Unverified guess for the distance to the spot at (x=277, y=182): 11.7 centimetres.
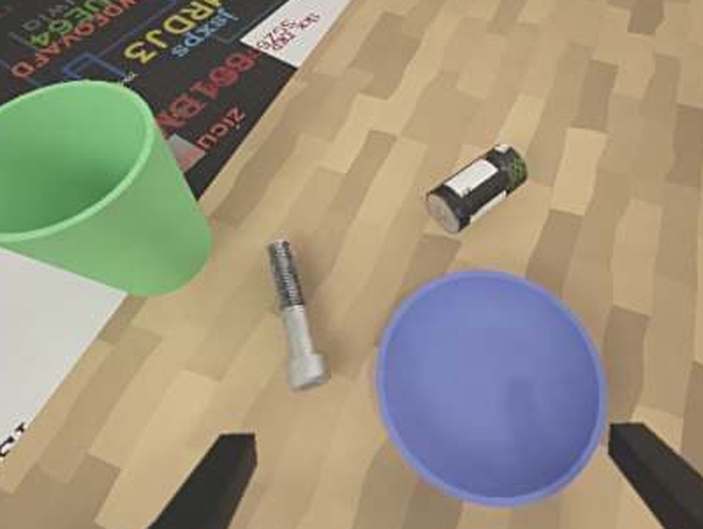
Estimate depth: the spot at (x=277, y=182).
25.1 centimetres
